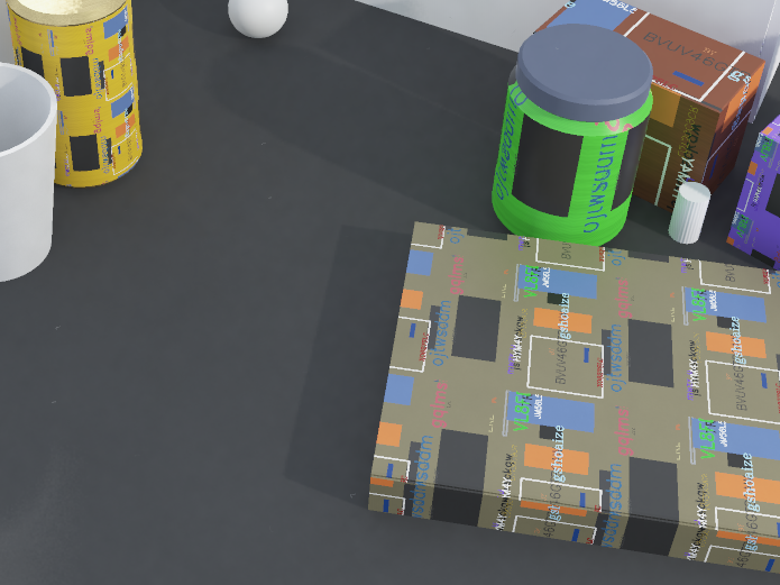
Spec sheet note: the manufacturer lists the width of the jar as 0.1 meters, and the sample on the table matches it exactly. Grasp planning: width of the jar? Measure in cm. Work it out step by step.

Physical size = 10.0 cm (as stated)
There's nothing to calculate: the width is 10.0 cm.
